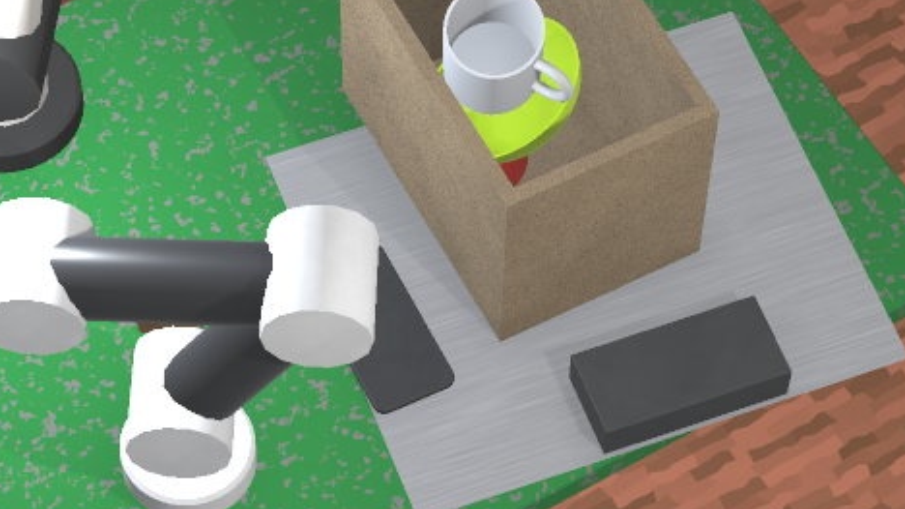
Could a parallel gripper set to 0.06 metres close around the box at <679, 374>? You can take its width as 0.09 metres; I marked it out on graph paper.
No.
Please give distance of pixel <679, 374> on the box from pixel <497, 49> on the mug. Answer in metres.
About 0.33 metres.
